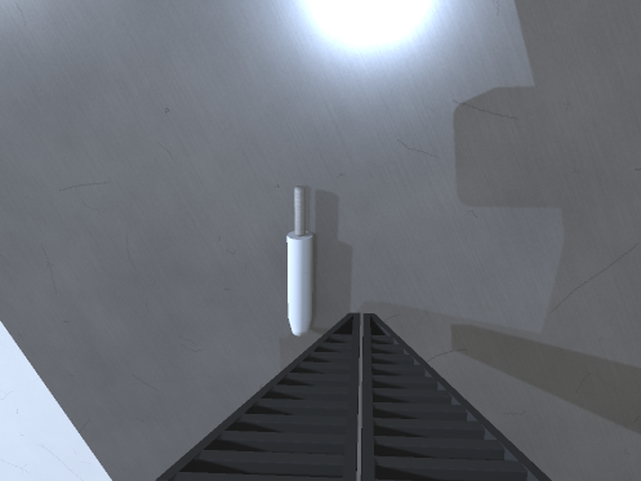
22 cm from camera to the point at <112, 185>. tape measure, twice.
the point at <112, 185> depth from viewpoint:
22 cm
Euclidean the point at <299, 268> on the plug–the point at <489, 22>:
11 cm
